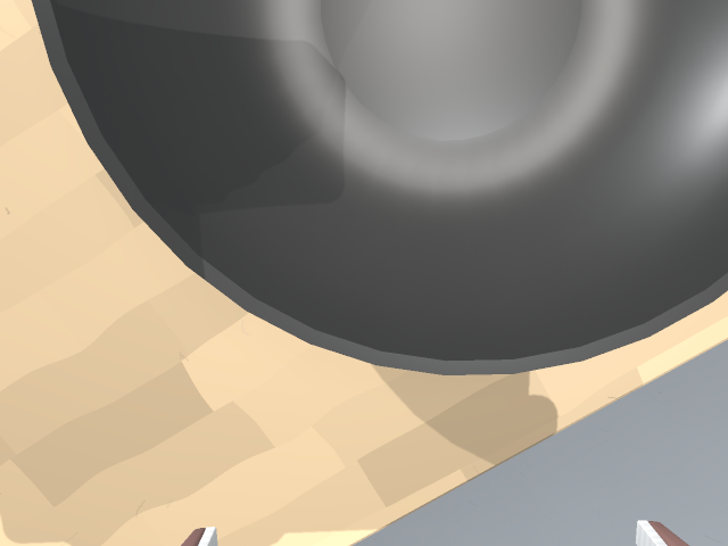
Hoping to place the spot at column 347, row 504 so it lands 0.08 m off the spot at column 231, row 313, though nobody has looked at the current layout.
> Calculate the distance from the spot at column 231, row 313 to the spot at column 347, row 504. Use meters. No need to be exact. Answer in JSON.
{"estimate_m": 0.07}
